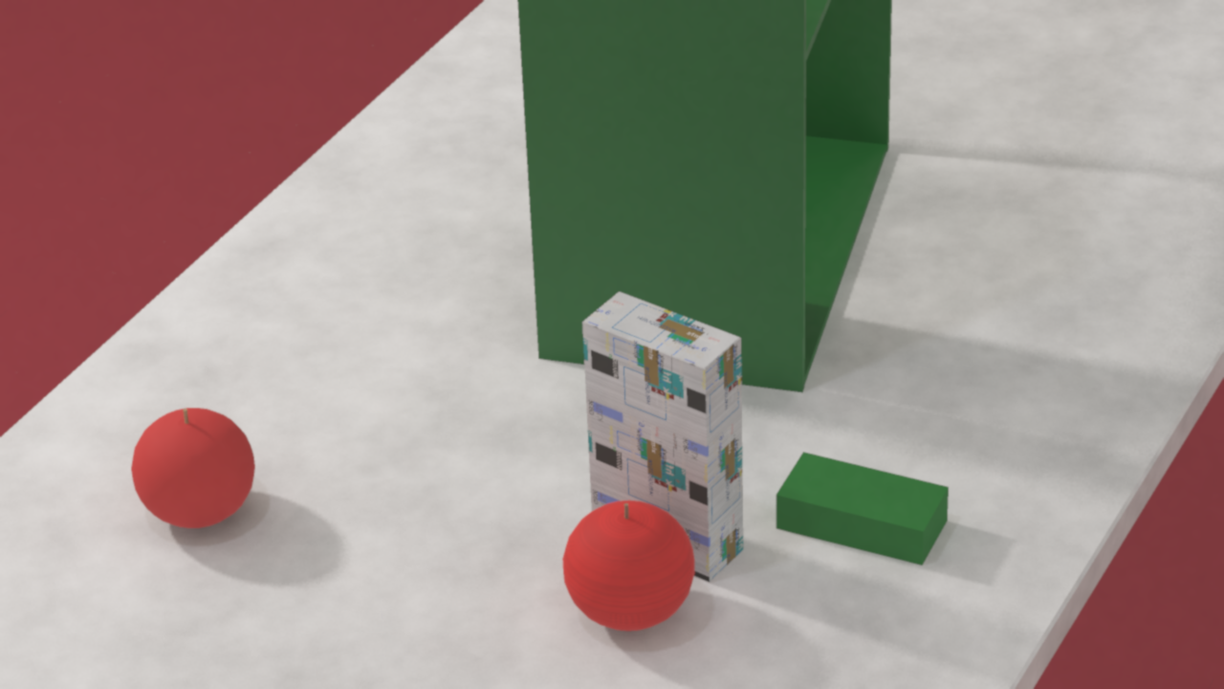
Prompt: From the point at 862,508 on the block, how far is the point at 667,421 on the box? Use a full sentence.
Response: A string stretched from the point at 862,508 on the block to the point at 667,421 on the box would measure 0.15 meters.

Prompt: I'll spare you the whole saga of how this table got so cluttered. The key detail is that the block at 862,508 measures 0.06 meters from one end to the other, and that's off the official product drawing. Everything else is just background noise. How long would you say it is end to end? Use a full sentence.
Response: Along its longest axis, the block at 862,508 measures 0.06 meters.

